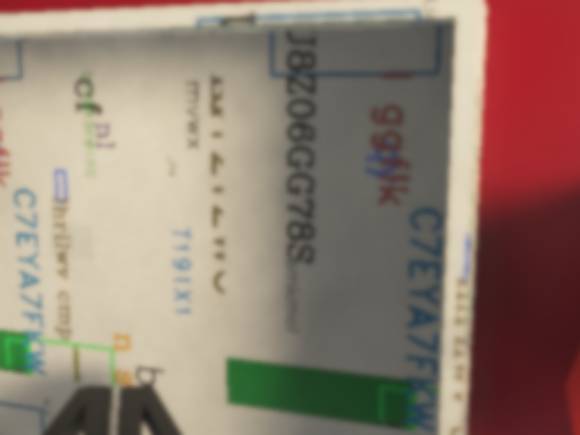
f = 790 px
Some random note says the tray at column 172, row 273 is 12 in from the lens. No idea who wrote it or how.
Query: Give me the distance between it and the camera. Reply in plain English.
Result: About 5.5 in from the camera.
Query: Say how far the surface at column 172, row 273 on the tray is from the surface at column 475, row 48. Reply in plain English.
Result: It comes to 2.8 in.
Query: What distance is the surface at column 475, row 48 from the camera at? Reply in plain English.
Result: It's roughly 3.5 in from the lens.
